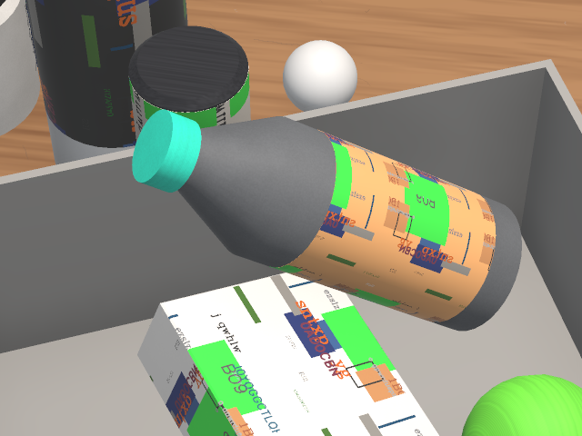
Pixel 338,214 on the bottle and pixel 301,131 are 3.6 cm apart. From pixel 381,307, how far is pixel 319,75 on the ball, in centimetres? 13.2
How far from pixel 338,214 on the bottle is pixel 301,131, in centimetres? 3.6
